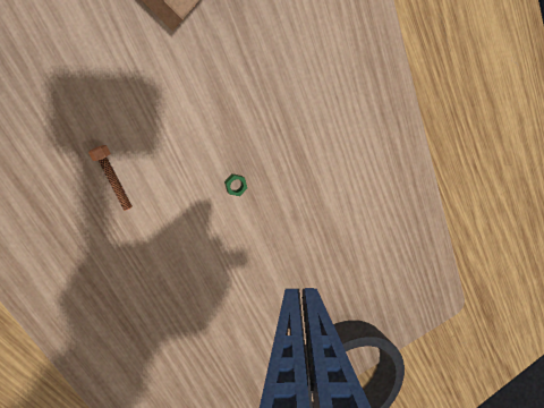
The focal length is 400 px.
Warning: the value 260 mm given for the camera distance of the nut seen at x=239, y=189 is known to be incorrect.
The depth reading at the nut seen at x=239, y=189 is 262 mm.
